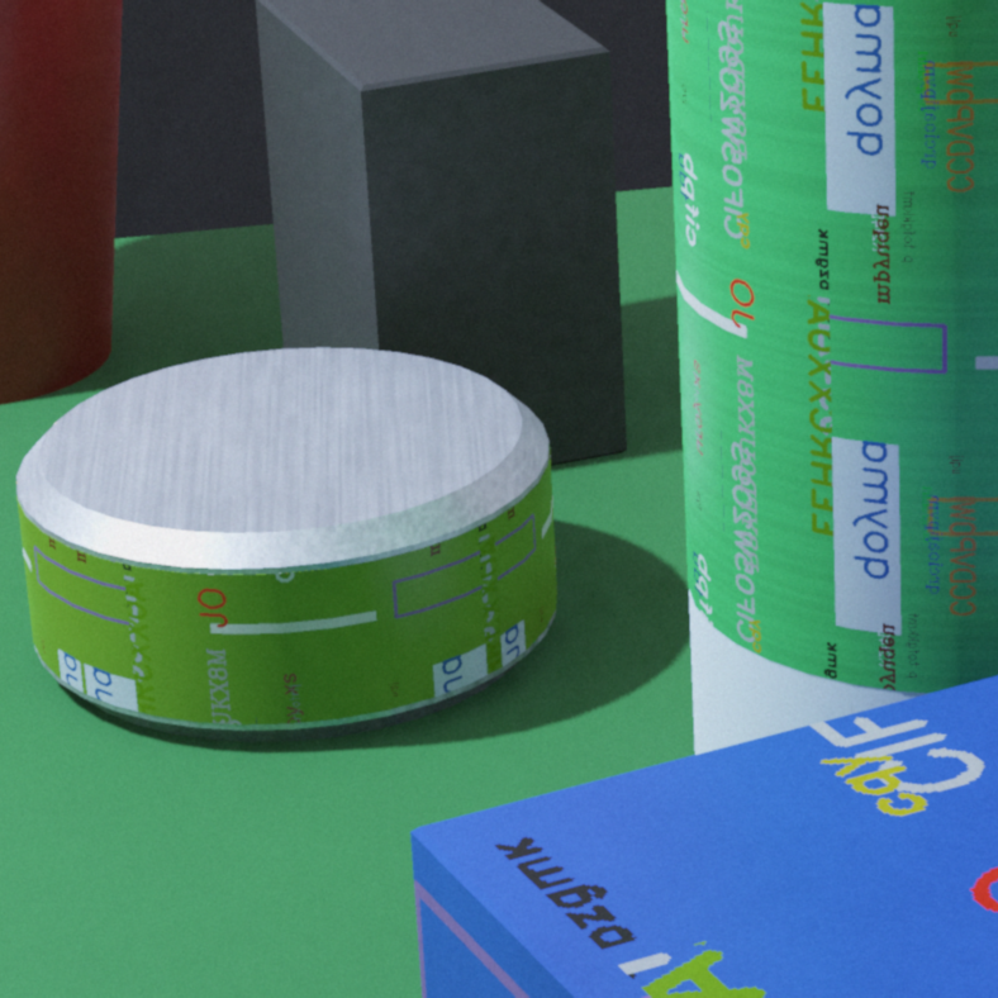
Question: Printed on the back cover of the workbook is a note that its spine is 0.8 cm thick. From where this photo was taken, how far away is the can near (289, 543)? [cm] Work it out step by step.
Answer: Physical size: about 8.3 cm
Edge pixels: (25, 571), (552, 518)
Size in pixels = sqrt((552 - 25)^2 + (571 - 518)^2) = 530 px
Focal length: about 3750 px
Depth = focal length * physical size / size in pixels = 3750 * 8.3 / 530 = 58.7 cm
